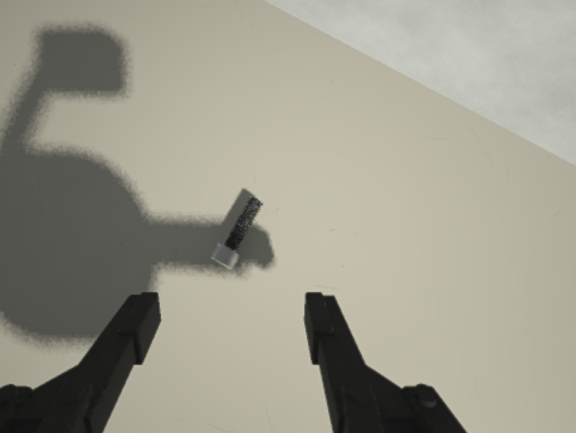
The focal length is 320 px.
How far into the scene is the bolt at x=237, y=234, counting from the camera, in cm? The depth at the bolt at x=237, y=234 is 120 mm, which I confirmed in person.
12

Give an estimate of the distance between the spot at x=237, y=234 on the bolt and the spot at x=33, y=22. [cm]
17.7

